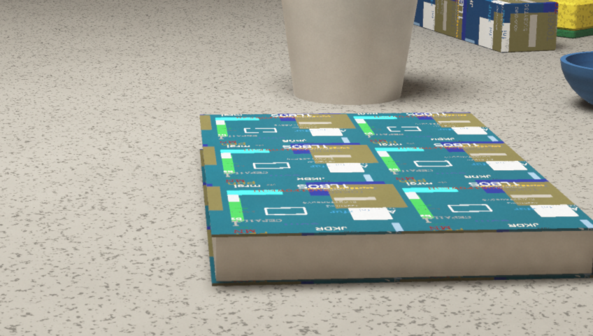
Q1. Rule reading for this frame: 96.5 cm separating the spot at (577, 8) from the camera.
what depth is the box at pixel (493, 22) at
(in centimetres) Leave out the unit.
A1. 90.4

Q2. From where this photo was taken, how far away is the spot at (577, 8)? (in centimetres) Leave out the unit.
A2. 96.5

